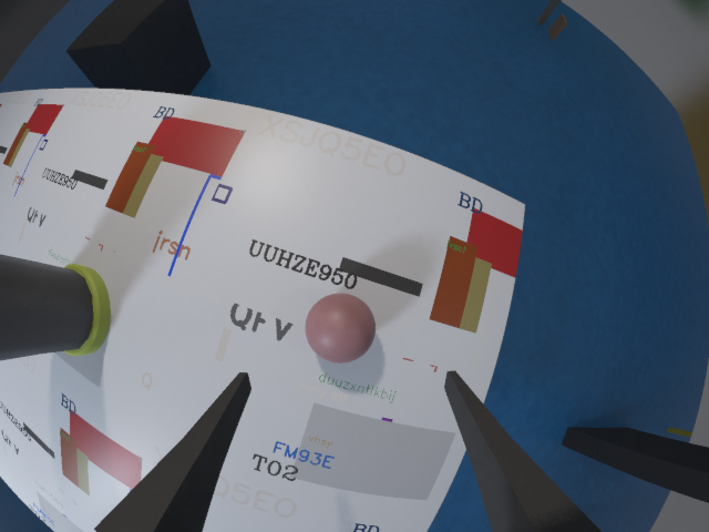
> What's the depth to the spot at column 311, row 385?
~0.223 m.
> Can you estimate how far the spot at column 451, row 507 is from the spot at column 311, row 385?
~1.409 m.
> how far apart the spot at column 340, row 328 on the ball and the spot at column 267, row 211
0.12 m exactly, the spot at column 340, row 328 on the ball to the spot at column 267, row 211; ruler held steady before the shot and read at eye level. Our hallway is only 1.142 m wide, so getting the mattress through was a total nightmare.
0.12 m.
